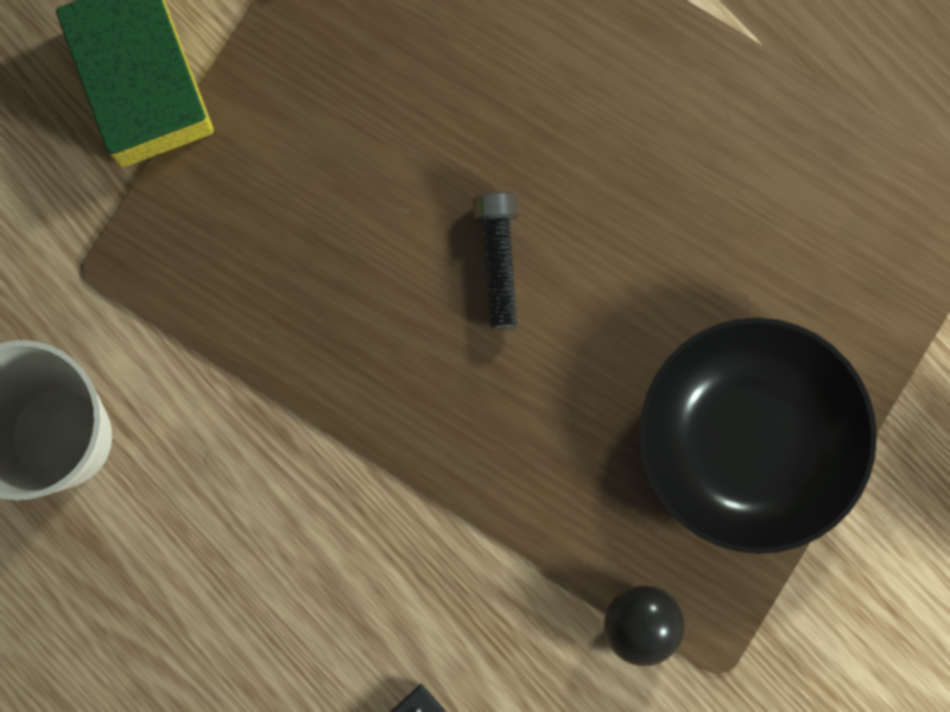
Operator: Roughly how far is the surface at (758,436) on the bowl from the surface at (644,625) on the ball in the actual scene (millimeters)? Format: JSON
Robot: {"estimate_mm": 128}
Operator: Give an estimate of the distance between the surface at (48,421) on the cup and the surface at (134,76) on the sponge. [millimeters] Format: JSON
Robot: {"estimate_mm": 194}
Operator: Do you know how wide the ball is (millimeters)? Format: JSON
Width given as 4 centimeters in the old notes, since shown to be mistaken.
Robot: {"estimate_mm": 42}
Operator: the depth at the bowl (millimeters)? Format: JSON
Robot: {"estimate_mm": 1118}
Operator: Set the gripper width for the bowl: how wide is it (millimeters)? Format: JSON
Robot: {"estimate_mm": 125}
